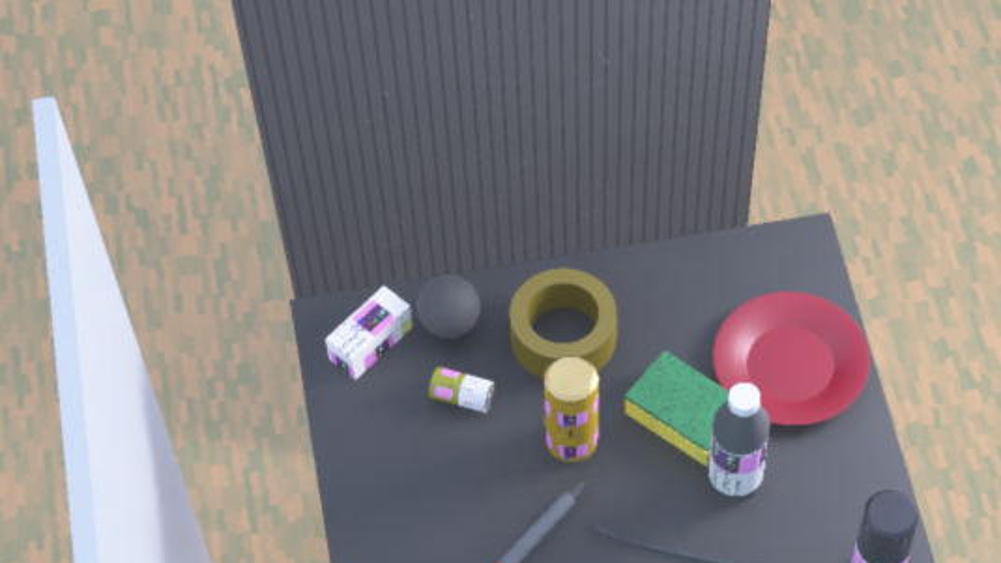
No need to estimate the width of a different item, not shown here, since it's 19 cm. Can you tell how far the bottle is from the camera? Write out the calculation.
Physical span ~ 5.4 cm
Opposite edges: (711, 440), (765, 446)
Span in pixels = sqrt((765 - 711)**2 + (446 - 440)**2) = 54 px
Focal length ~ 2230 px
Distance = focal length * physical span / span in pixels = 2230 * 5.4 / 54 = 223.0 cm
